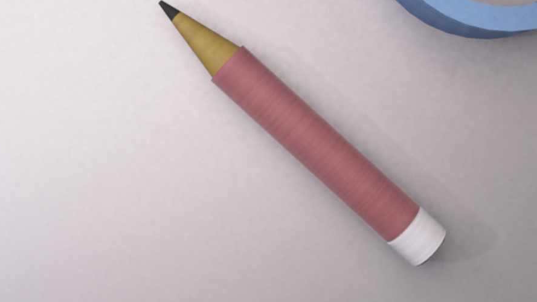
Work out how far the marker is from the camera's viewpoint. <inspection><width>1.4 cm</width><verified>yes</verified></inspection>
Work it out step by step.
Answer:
Actual span = 1.4 cm (given)
Edges: (280, 145), (313, 109)
Span in the image = sqrt((313 - 280)**2 + (145 - 109)**2) = 49 px
Focal length ~ 700 px
Depth = focal length * actual span / span in the image = 700 * 1.4 / 49 = 20.0 cm
